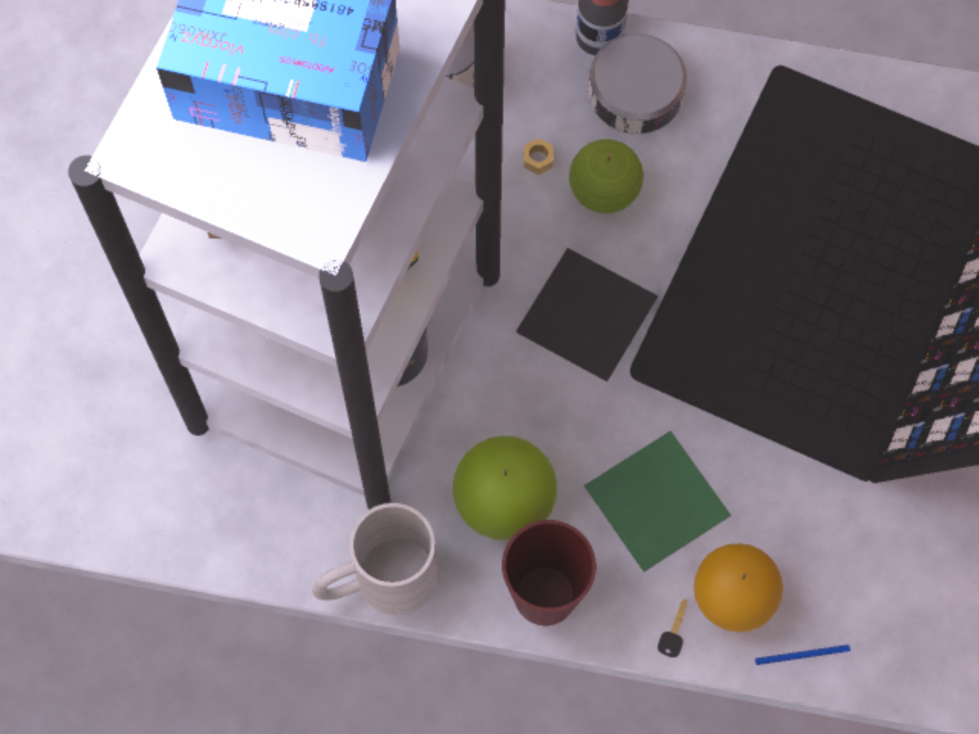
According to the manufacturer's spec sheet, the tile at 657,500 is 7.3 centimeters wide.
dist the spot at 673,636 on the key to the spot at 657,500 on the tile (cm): 9.7
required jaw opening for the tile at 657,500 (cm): 7.3
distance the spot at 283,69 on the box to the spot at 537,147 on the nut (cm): 51.7
